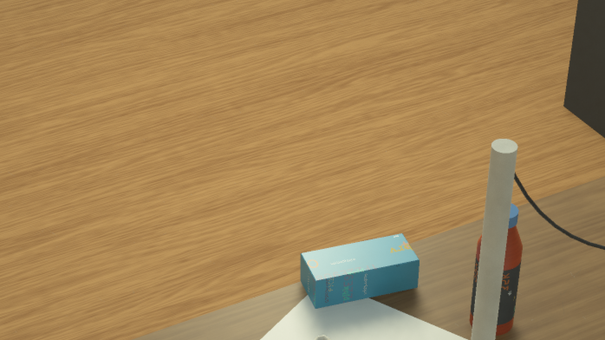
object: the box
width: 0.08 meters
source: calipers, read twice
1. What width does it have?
0.08 meters wide.
